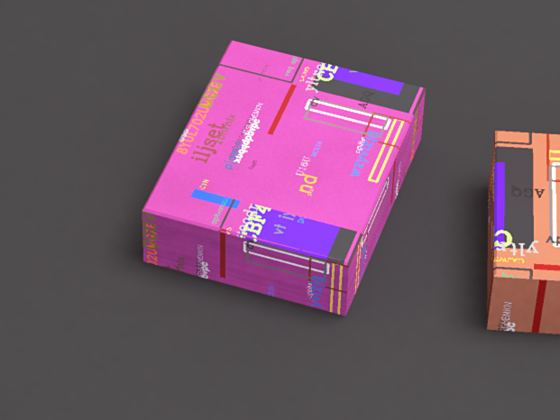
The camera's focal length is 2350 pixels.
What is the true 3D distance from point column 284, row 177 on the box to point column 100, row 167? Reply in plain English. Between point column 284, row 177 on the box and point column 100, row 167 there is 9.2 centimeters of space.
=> Going straight from point column 284, row 177 on the box to point column 100, row 167 covers 9.2 centimeters.
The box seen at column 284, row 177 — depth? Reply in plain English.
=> The box seen at column 284, row 177 is at a depth of 96.3 centimeters.
